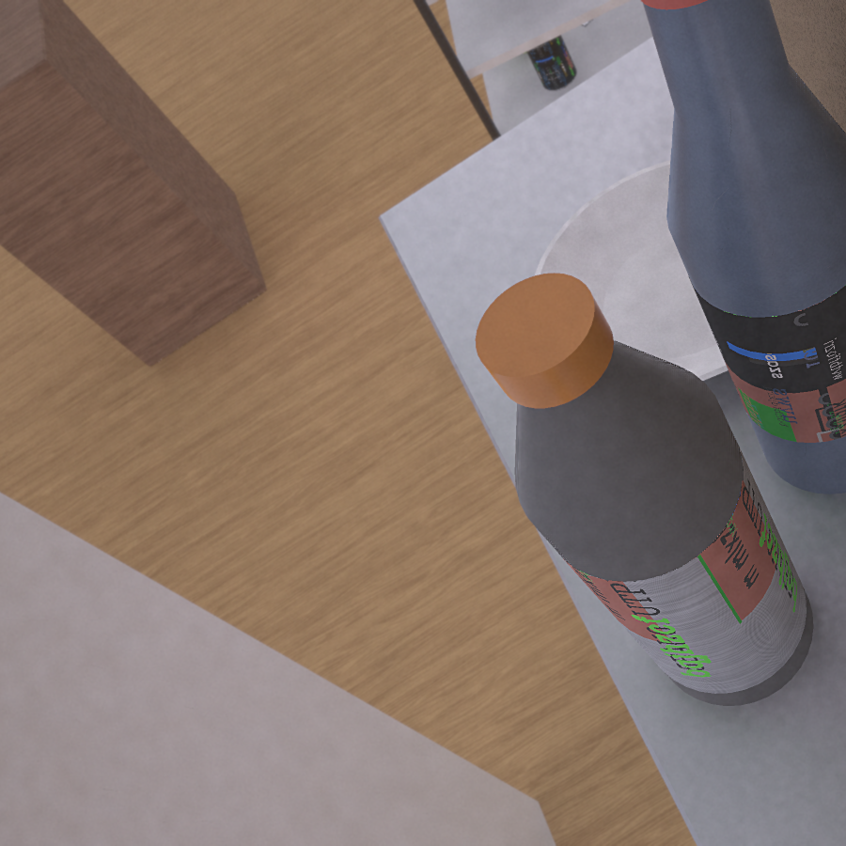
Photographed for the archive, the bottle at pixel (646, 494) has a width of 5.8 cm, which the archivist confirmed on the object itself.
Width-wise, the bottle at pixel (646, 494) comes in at 5.8 cm.
